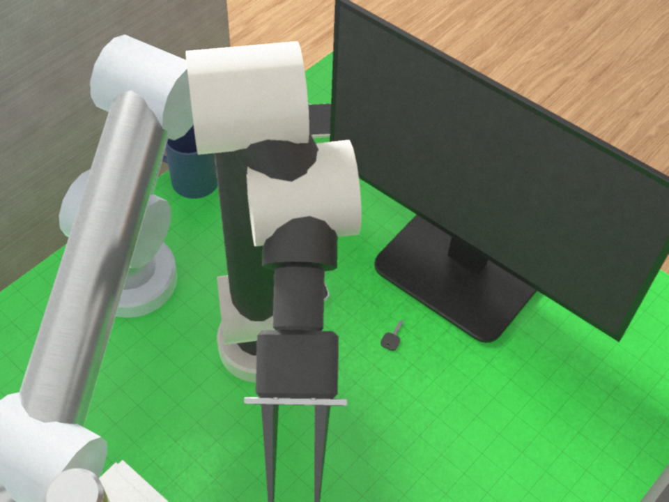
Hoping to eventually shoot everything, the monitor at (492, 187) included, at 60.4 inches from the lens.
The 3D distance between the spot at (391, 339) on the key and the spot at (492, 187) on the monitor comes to 10.5 inches.
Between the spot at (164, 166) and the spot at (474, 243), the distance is 35.6 inches.
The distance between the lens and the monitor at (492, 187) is 48.3 inches.
